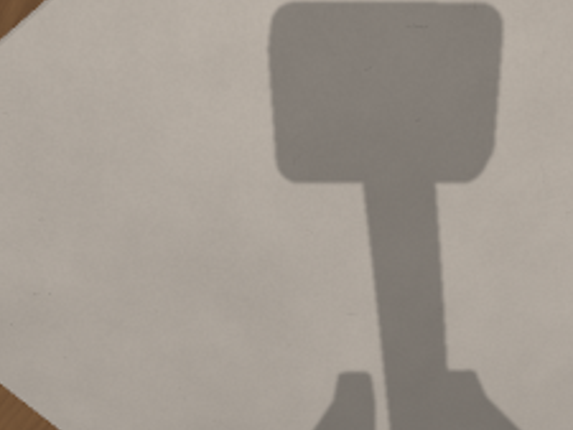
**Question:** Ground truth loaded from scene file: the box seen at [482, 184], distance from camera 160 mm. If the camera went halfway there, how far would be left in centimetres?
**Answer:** 8 centimetres

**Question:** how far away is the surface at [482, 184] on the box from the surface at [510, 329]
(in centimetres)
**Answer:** 4.5 centimetres

